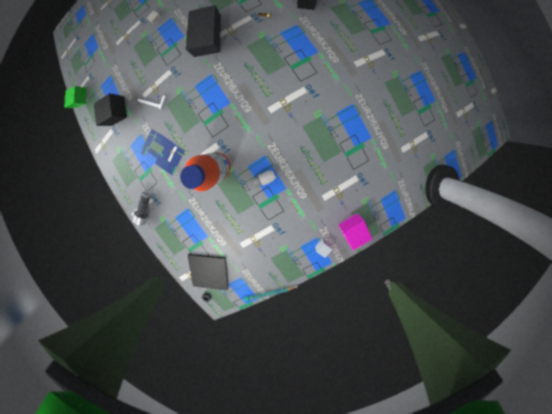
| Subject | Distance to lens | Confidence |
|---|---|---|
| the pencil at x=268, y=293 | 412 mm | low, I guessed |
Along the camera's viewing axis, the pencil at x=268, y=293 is 419 mm out.
